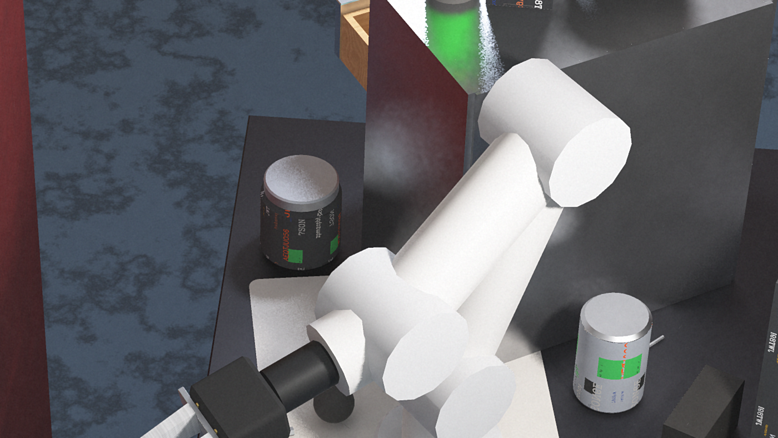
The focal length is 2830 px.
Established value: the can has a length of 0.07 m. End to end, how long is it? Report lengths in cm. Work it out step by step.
Actual span ≈ 7.0 cm (given)
There's nothing to calculate: the length is 7.0 cm.
